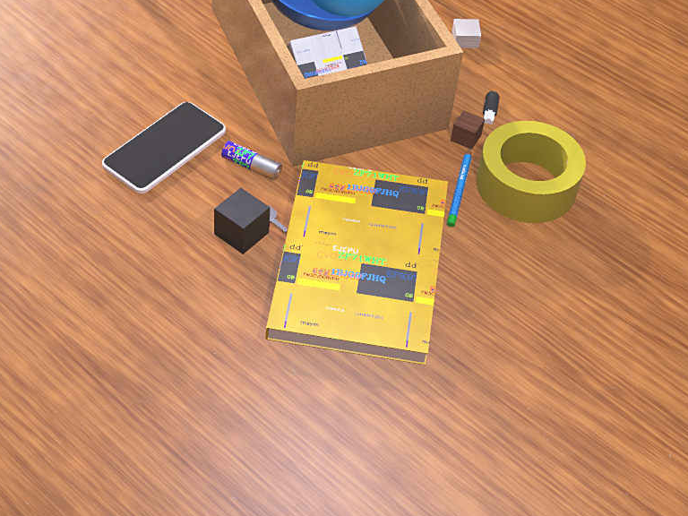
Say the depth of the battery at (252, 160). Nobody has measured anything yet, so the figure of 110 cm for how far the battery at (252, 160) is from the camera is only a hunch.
The depth at the battery at (252, 160) is 140 cm.
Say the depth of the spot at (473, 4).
Along the camera's viewing axis, the spot at (473, 4) is 164 cm out.
